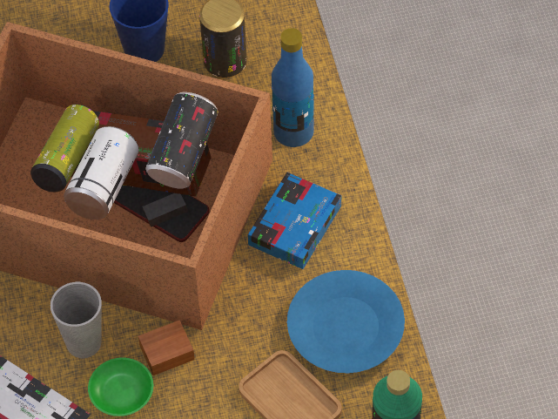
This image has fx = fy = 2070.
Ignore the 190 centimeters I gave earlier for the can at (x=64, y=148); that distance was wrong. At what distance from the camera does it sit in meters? 2.89 meters
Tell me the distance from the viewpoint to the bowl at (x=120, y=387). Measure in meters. 2.85 meters
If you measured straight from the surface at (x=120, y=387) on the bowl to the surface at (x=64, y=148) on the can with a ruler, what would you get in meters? 0.34 meters
